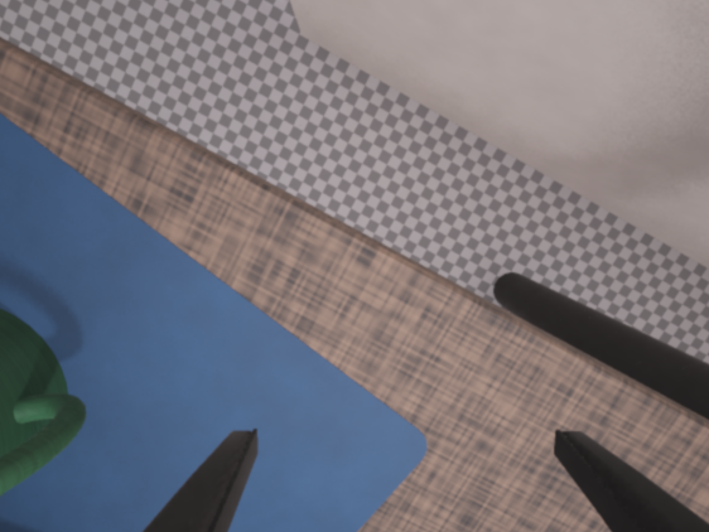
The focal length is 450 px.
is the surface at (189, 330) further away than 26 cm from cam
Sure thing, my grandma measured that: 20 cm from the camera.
No

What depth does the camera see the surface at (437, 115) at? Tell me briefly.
103.2 cm from the camera.

